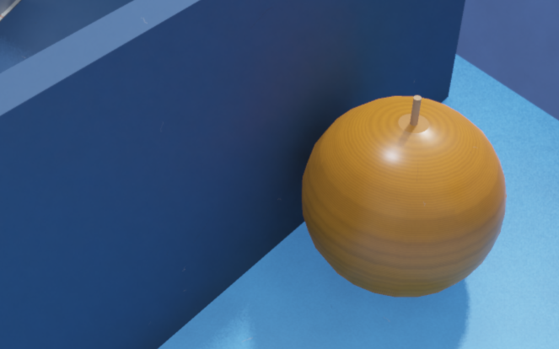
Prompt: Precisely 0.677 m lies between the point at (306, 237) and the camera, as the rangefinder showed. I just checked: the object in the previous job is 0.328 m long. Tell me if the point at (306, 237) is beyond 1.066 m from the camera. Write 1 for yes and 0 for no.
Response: 0

